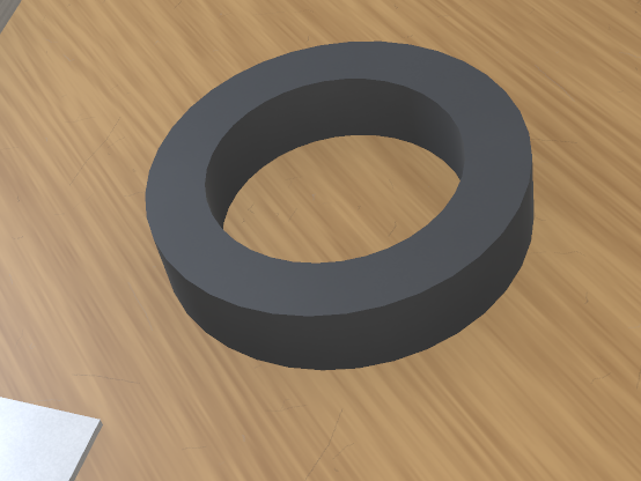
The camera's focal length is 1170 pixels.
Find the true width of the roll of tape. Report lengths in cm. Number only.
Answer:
10.8
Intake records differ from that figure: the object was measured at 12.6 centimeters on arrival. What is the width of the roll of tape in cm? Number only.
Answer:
12.6
